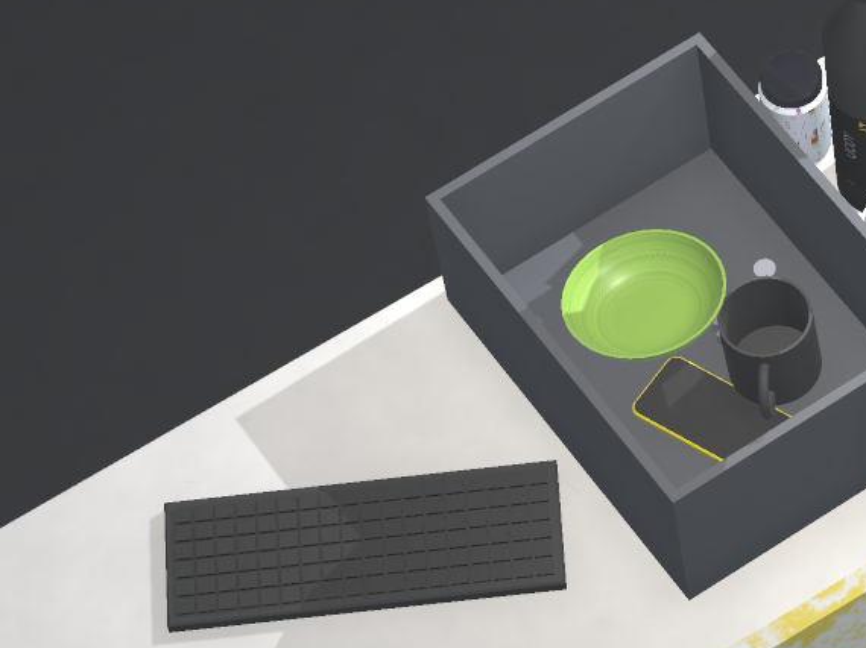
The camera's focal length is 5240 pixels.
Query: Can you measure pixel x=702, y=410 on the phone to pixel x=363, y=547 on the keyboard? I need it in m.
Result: 0.33
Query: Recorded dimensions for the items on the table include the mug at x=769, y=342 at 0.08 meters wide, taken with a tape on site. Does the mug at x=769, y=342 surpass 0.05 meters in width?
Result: Yes
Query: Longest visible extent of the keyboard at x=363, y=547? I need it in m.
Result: 0.34
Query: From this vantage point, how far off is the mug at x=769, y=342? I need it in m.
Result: 4.53
